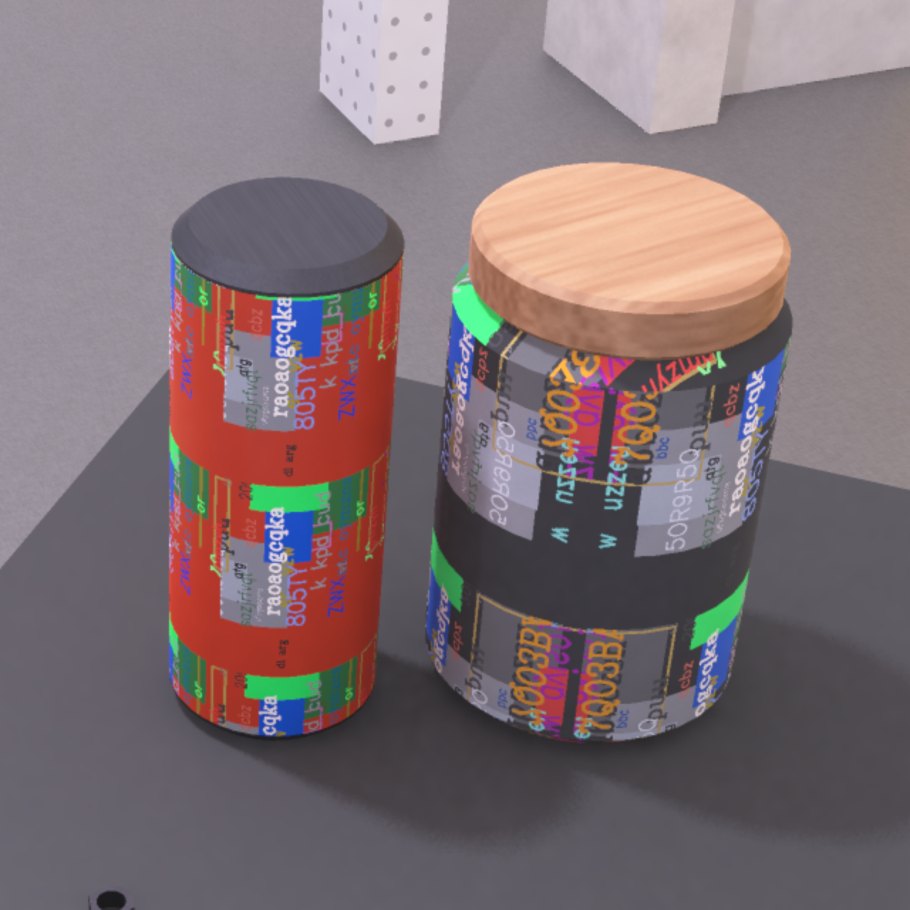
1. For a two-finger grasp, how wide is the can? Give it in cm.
5.2 cm.
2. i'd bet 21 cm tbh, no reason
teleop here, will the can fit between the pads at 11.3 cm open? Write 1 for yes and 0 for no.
1
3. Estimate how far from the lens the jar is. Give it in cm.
50.8 cm.
